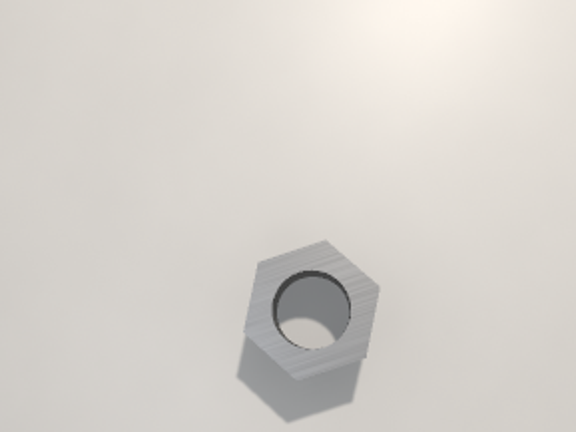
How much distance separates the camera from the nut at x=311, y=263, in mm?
Around 210 millimeters.
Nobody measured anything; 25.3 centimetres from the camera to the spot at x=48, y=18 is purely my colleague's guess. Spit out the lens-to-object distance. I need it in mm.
Around 254 millimeters.
